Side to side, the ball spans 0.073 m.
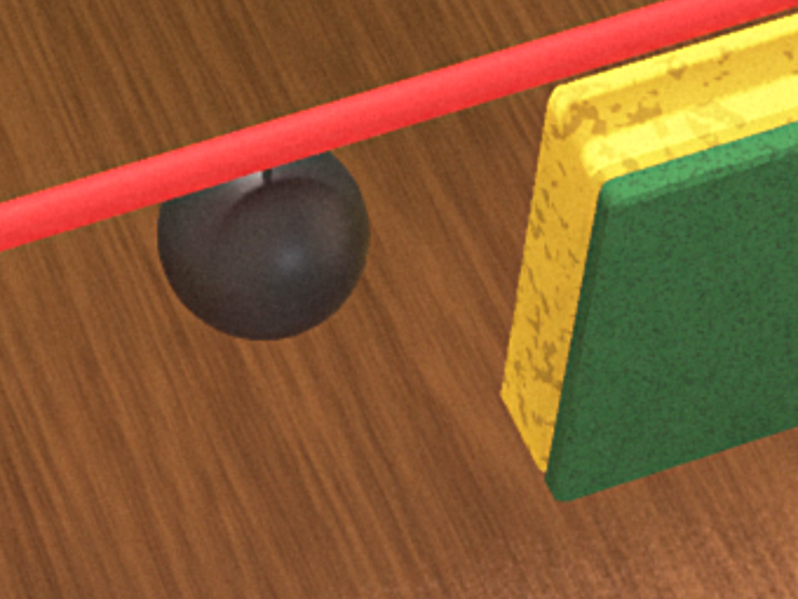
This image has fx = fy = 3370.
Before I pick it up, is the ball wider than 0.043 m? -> yes
